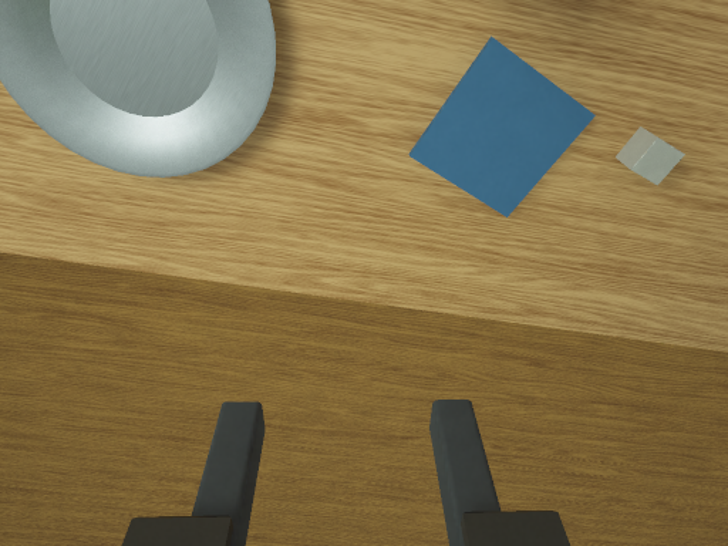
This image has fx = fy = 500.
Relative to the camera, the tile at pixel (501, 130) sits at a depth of 399 mm.
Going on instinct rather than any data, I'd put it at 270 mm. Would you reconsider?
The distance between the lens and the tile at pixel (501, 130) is 399 mm.
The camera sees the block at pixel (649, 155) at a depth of 389 mm.
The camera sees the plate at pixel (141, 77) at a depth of 376 mm.
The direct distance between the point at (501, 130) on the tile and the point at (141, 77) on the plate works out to 277 mm.
